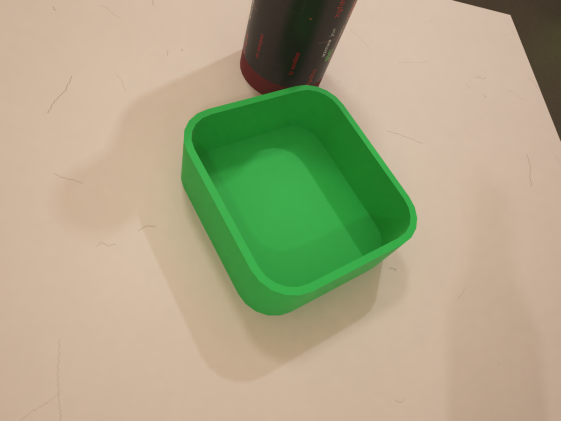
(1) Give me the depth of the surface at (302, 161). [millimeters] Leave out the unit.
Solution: 284
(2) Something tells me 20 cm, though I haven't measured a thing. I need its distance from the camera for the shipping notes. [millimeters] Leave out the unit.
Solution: 284
